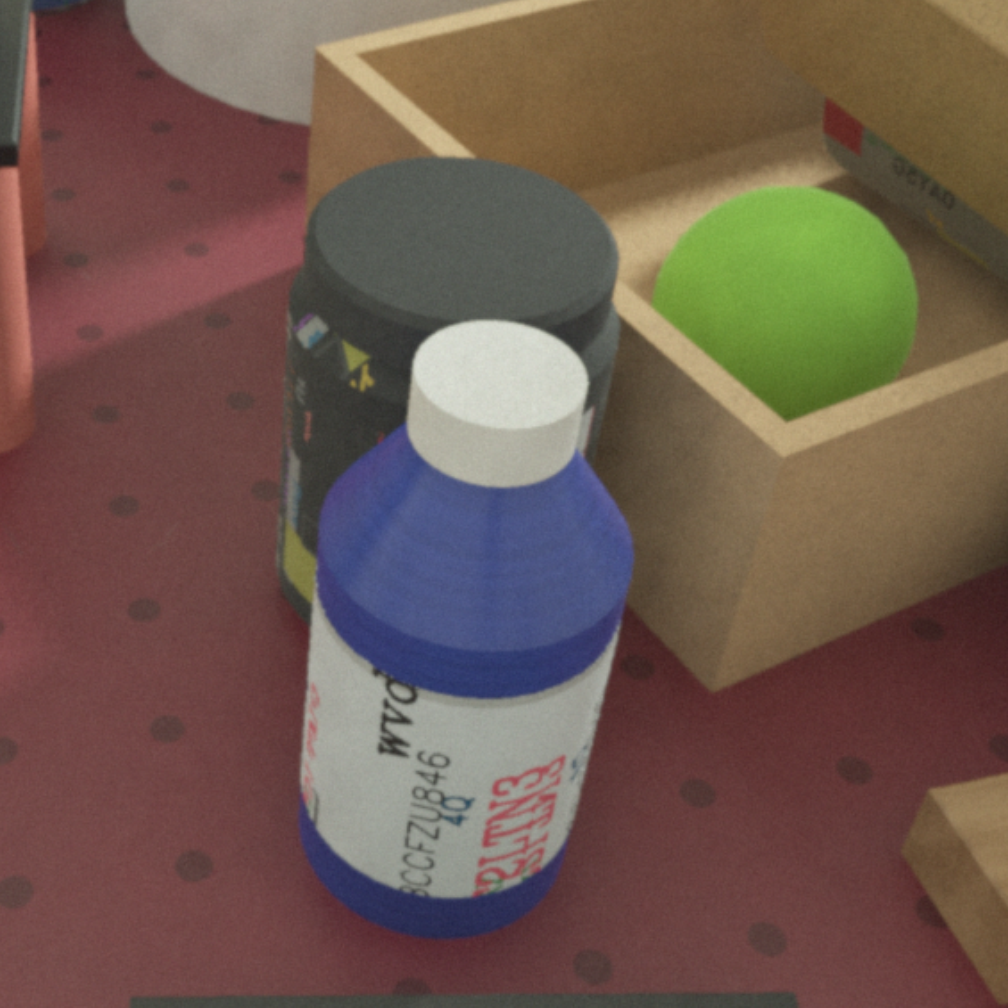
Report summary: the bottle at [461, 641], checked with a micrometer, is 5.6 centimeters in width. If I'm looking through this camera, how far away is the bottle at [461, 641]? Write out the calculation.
Actual span = 5.6 cm (as stated)
Edges: (313, 617), (614, 642)
Span in the image = √((614 − 313)² + (642 − 617)²) = 302 px
Focal length ≈ 1720 px
Depth = focal length × actual span / span in the image = 1720 × 5.6 / 302 = 31.9 cm
